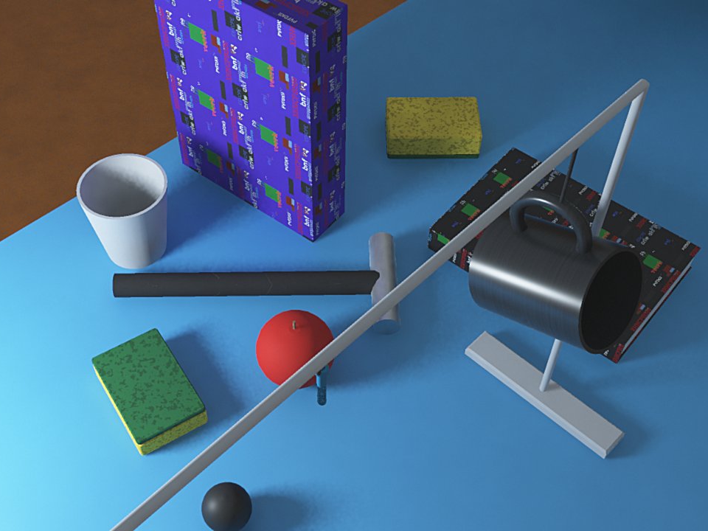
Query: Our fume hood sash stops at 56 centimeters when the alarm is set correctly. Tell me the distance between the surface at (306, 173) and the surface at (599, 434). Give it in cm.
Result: around 37 centimeters
